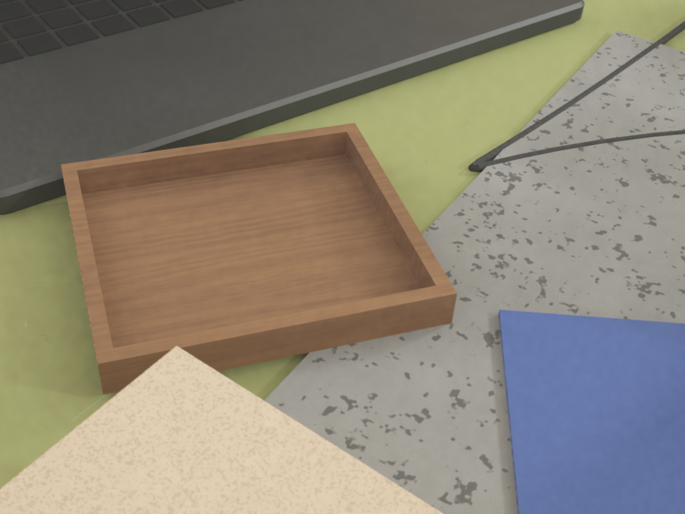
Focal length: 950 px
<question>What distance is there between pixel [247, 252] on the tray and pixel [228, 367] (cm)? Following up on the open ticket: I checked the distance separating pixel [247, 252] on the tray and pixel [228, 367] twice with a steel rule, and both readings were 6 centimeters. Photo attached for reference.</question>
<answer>I get 6 centimeters.</answer>
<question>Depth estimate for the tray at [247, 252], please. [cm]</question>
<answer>38.3 centimeters from the camera.</answer>
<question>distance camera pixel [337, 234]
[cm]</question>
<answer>39.4 centimeters.</answer>
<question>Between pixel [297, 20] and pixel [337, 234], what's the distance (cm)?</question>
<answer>It comes to 17.5 centimeters.</answer>
